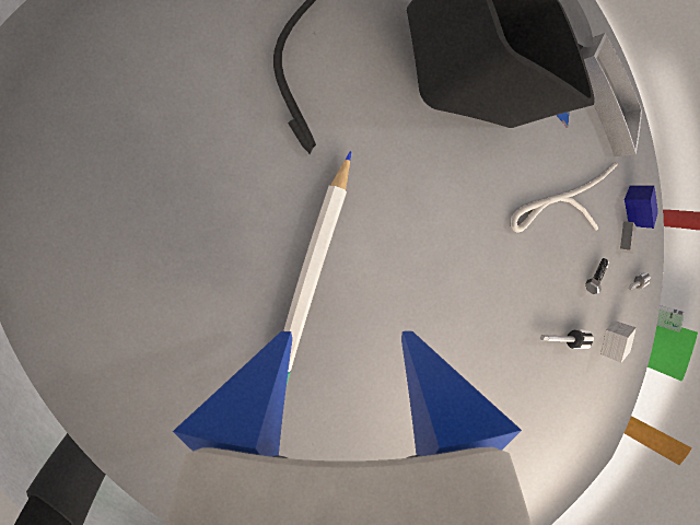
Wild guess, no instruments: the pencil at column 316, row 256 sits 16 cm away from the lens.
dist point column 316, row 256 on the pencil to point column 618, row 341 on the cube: 44.3 cm.
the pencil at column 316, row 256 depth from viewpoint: 14.3 cm.
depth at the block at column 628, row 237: 25.3 cm.
